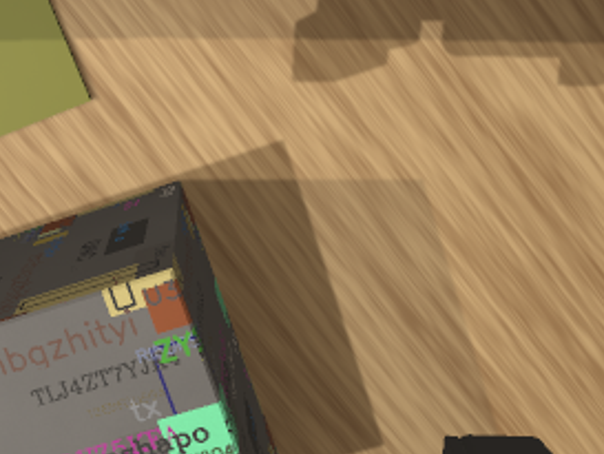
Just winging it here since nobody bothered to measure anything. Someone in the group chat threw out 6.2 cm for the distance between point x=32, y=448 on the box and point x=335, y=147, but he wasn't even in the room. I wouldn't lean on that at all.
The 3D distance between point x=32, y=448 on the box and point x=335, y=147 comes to 13.7 cm.
